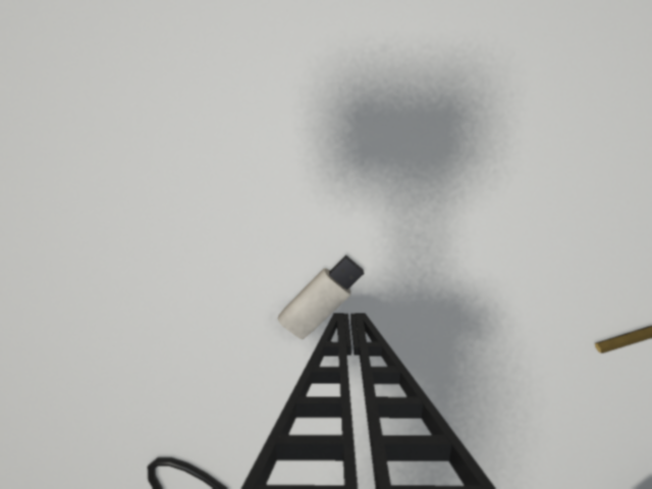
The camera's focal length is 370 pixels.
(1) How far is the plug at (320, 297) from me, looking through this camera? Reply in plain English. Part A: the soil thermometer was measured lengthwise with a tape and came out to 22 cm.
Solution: Roughly 17.6 cm from the viewpoint.
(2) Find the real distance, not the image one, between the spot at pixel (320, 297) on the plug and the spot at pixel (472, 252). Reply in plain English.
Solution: roughly 7.6 cm
